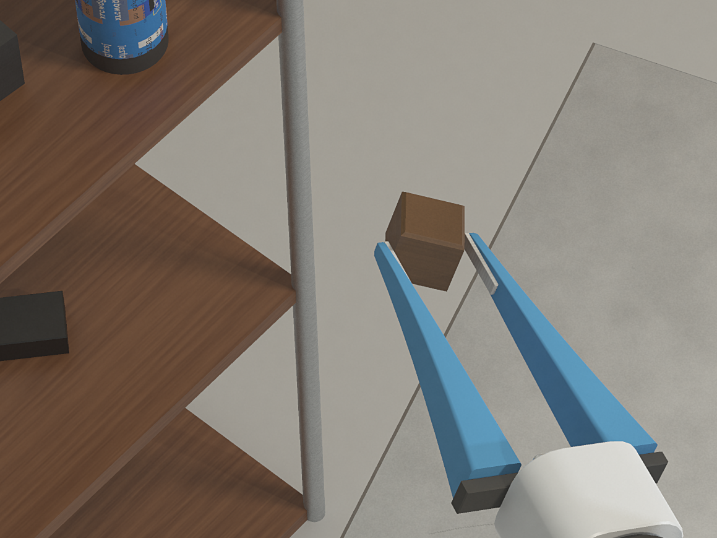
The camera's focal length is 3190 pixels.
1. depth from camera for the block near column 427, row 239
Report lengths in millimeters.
1206 millimeters
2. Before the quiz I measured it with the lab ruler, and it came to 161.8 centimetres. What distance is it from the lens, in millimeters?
1618 millimeters
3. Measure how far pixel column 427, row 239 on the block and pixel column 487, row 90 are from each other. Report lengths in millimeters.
1945 millimeters
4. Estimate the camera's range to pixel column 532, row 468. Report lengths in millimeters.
1509 millimeters
